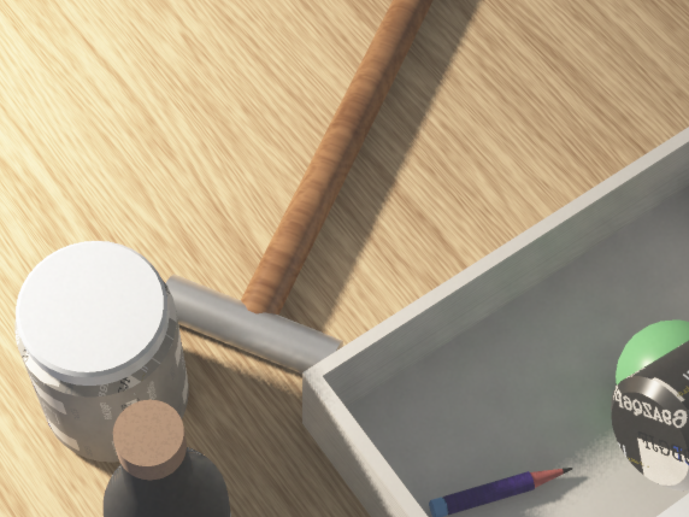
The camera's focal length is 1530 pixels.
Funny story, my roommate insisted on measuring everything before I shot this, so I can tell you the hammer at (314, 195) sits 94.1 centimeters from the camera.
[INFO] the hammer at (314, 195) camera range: 94.1 centimeters
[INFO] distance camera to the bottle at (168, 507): 68.9 centimeters
